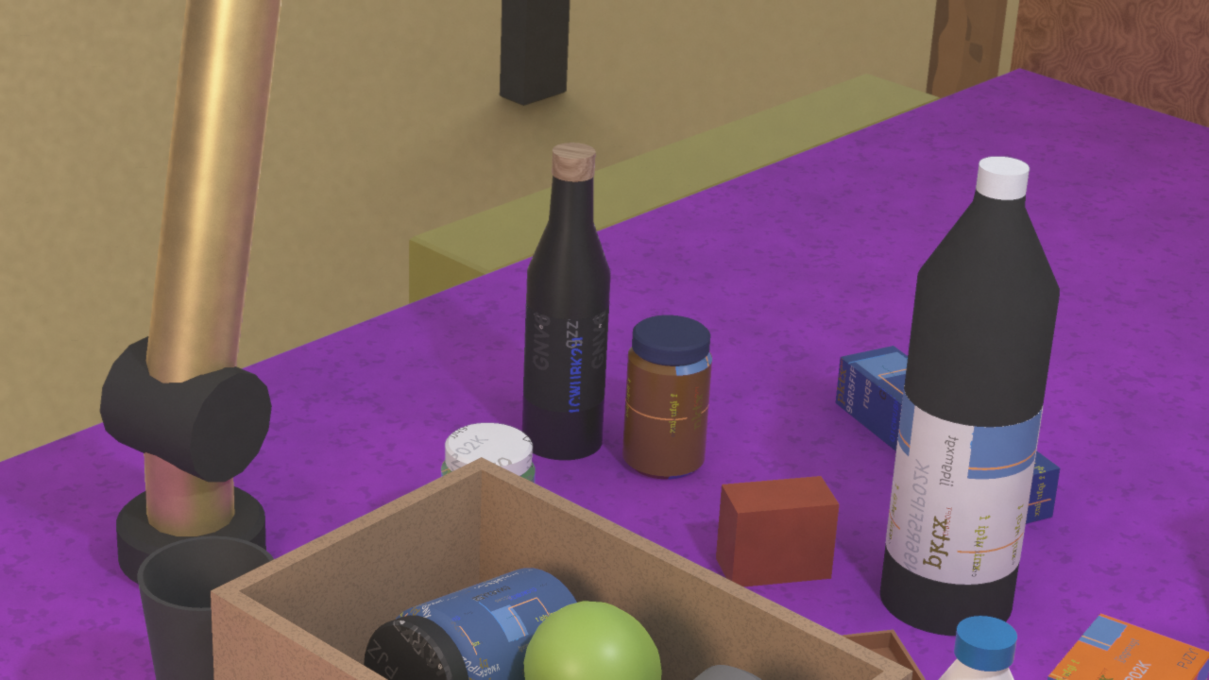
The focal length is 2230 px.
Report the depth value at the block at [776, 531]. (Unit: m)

Measured from the camera, the block at [776, 531] is 1.47 metres away.

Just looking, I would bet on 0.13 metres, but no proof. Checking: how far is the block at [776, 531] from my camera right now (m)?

Measured from the camera, the block at [776, 531] is 1.47 metres away.

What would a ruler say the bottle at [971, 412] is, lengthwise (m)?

The overall length of the bottle at [971, 412] works out to 0.32 metres.

